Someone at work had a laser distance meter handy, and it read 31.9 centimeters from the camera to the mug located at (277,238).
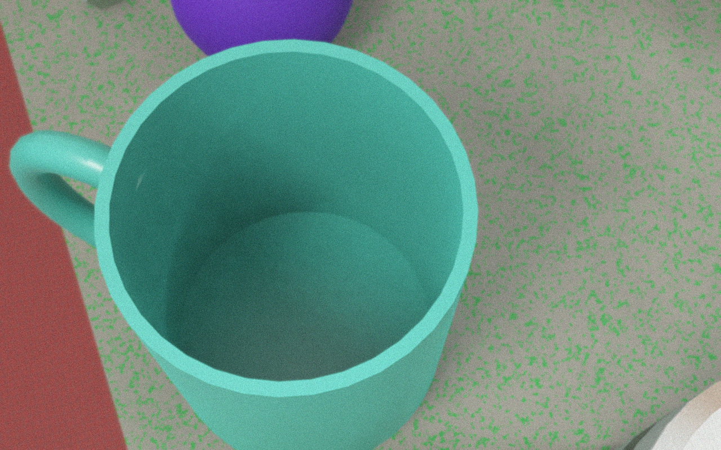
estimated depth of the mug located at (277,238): 31.9 centimeters
